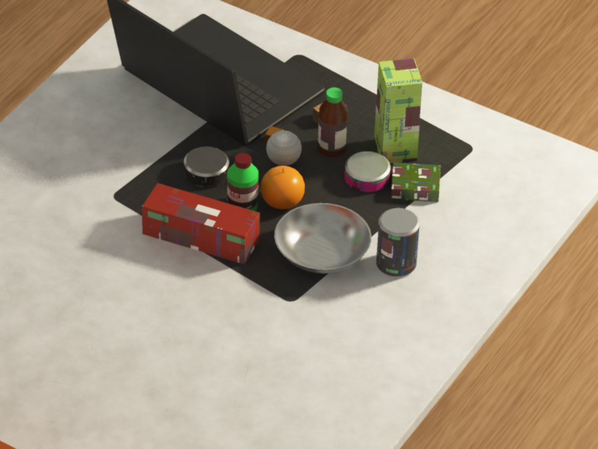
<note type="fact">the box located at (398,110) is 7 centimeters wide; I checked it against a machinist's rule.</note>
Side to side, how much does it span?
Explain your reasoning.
Actual size ~ 7.0 cm (as stated)
Answer: 7.0 cm
